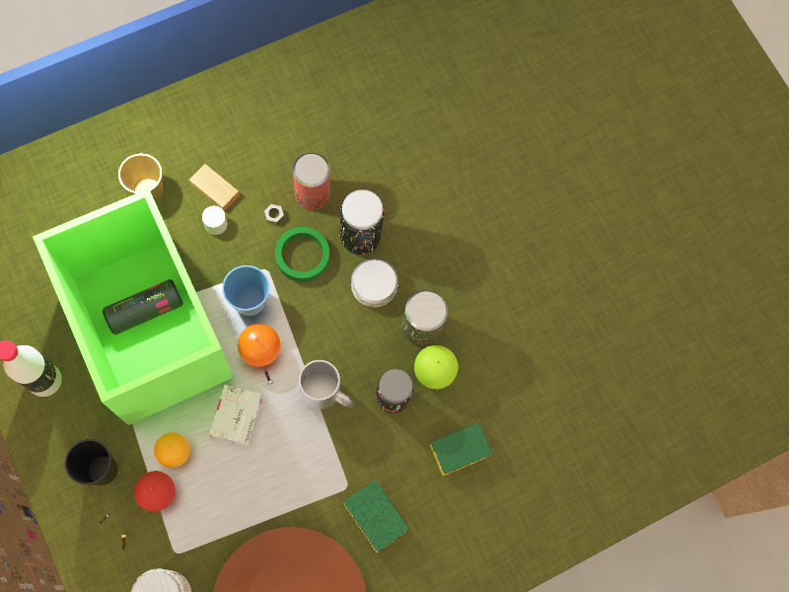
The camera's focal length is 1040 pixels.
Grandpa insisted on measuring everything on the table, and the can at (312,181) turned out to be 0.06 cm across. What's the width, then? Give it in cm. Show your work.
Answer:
0.06 cm can't be right, so I'll go by the picture.
Distance from the camera: about 183.9 cm
Opposite edges: (294, 181), (329, 181)
Size in the image = 329 - 294 = 35 px
True size = distance from the camera * size in the image / focal length = 183.9 * 35 / 1040 = 6.2 cm
